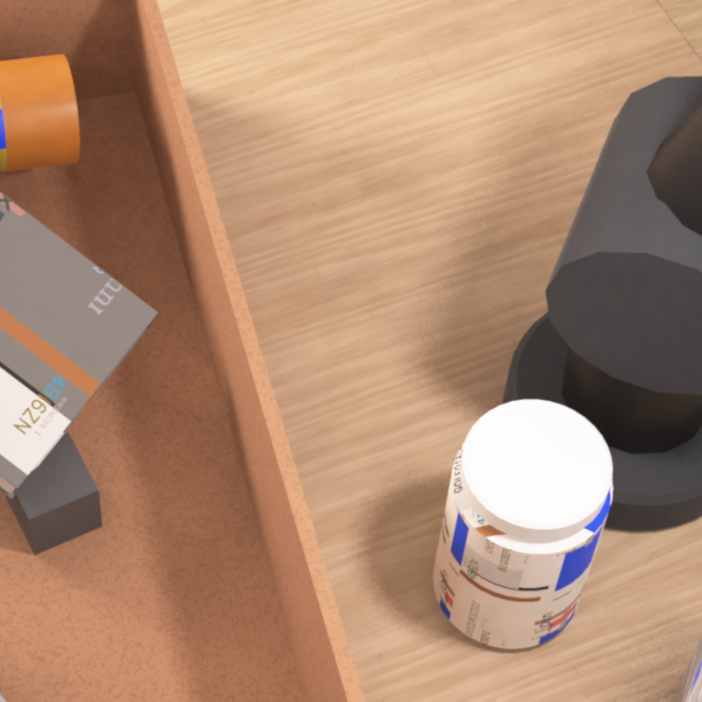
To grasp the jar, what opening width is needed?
7.3cm

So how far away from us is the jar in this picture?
93.6cm

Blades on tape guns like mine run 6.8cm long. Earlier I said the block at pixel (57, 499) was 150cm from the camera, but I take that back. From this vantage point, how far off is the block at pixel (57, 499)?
103.5cm

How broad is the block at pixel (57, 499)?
4.3cm

